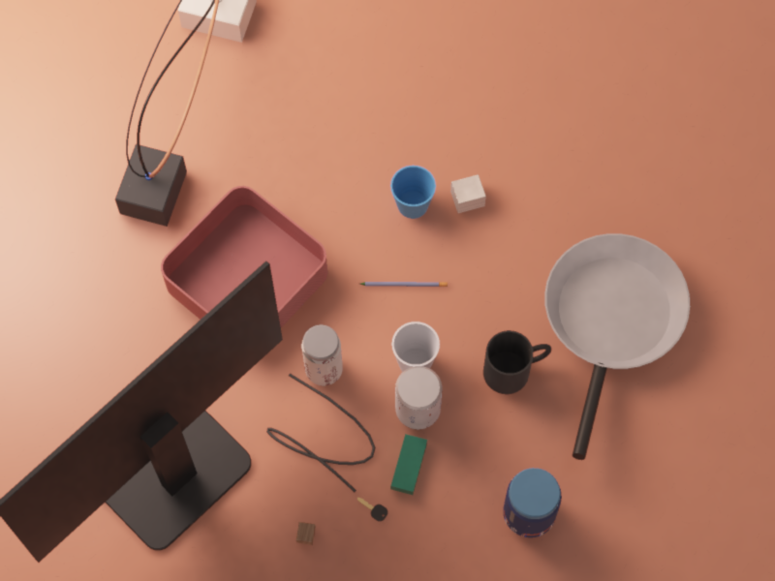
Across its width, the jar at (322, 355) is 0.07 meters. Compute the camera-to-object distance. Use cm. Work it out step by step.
Physical span ≈ 7.0 cm (as stated)
Opposite edges: (304, 356), (341, 353)
Span in pixels = √((341 - 304)² + (356 - 353)²) = 37 px
Focal length ≈ 1800 px
Depth = focal length × physical span / span in pixels = 1800 × 7.0 / 37 = 340.5 cm
